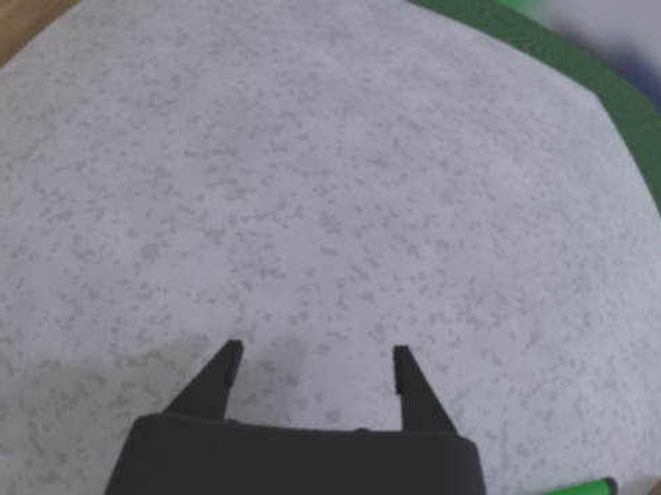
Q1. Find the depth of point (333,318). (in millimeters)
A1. 175

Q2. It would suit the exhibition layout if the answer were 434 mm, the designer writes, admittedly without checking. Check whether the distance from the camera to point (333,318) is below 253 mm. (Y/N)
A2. Y.

